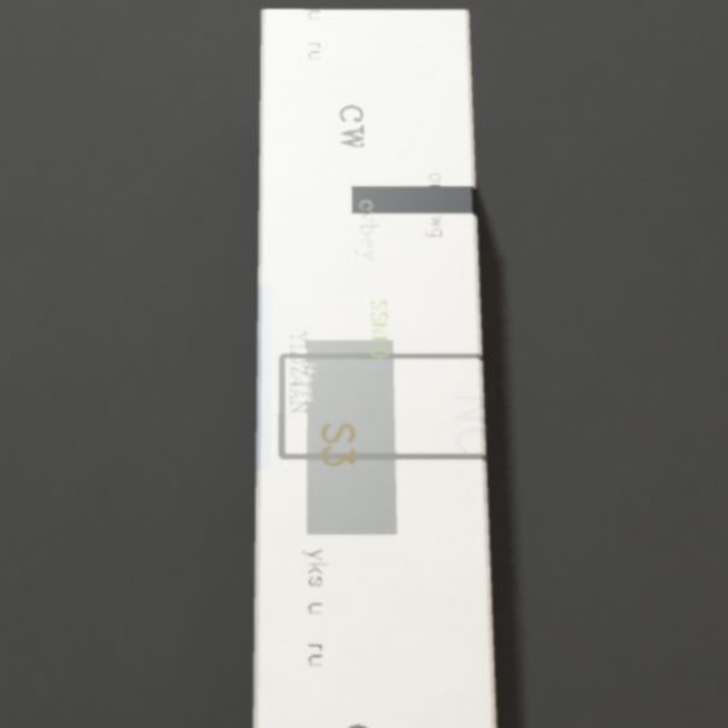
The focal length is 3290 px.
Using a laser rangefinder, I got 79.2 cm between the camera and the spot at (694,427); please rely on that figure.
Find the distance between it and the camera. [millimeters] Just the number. 792
